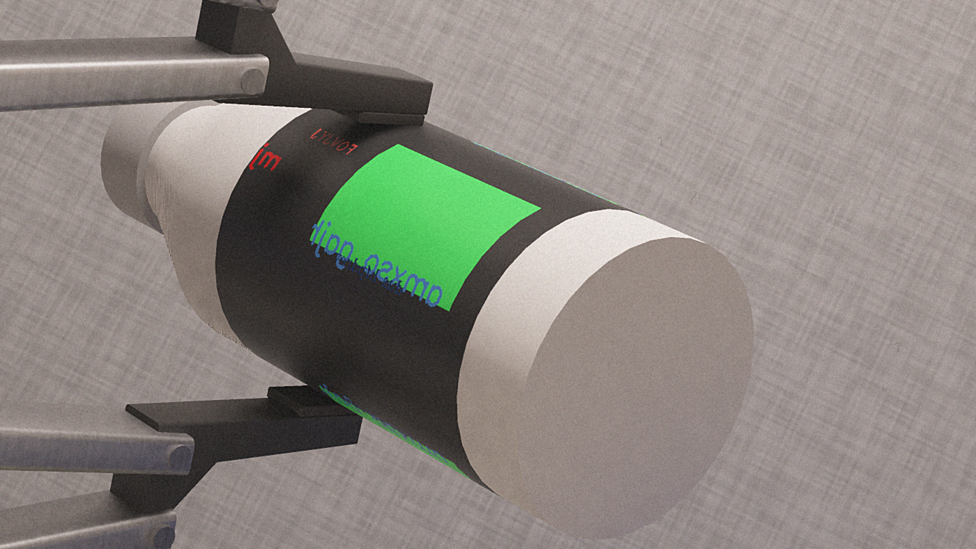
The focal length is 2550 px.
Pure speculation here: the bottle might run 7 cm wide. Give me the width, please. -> about 5 cm
